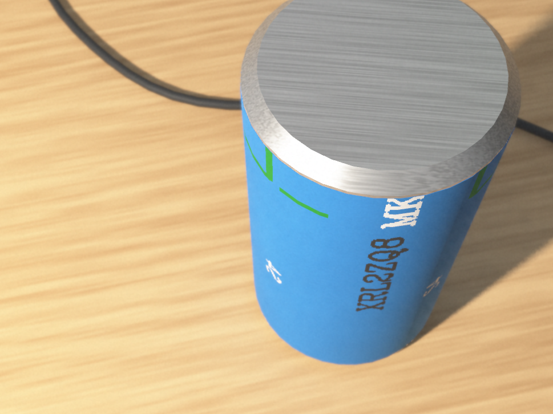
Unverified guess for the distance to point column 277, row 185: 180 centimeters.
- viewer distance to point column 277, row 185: 18 centimeters
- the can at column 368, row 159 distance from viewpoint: 16.4 centimeters
